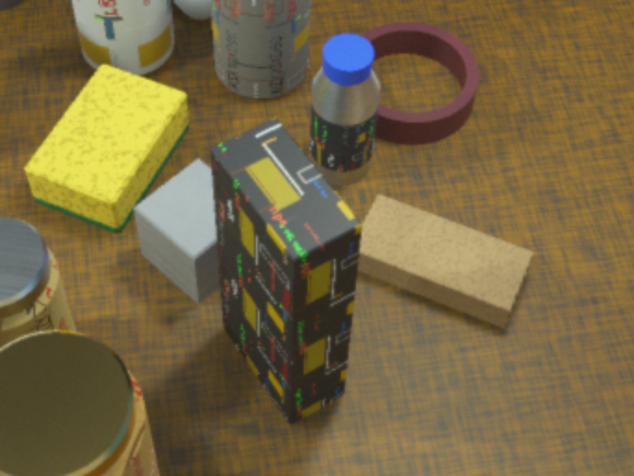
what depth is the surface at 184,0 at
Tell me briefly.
The distance between the lens and the surface at 184,0 is 806 millimetres.
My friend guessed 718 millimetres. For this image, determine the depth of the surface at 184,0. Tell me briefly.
The surface at 184,0 is at a depth of 806 millimetres.
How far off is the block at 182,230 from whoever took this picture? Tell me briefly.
The camera is separated from the block at 182,230 by 657 millimetres.
